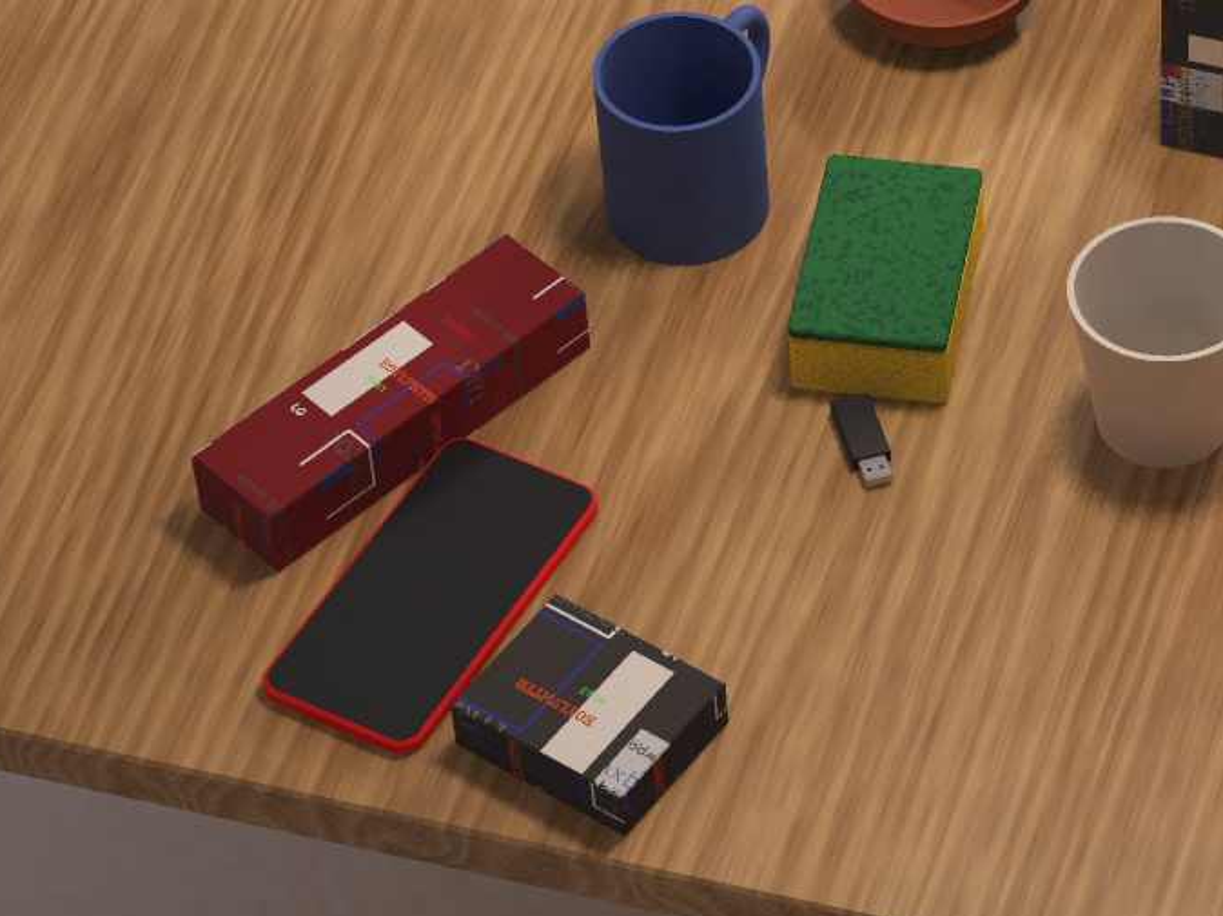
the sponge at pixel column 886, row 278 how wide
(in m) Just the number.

0.07

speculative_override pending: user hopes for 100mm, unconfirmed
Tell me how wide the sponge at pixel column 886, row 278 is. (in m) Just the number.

0.07

